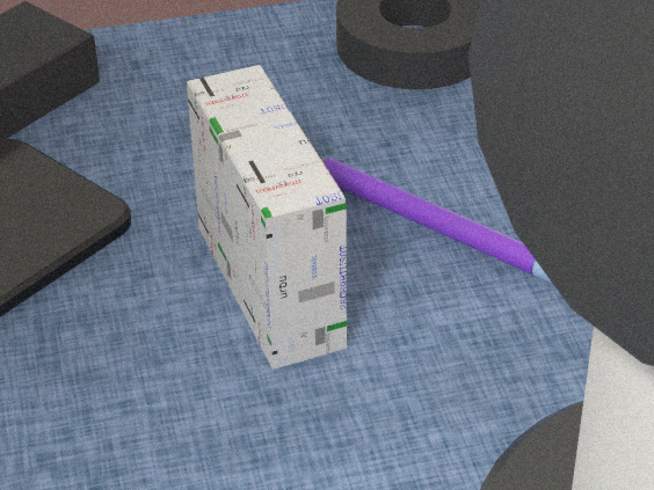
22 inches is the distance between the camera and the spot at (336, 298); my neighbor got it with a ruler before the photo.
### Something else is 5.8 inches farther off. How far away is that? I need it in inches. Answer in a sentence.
That comes to 27.8 inches.

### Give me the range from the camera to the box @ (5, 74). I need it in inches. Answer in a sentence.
Seen from the camera, the box @ (5, 74) lies at a depth of 26.3 inches.

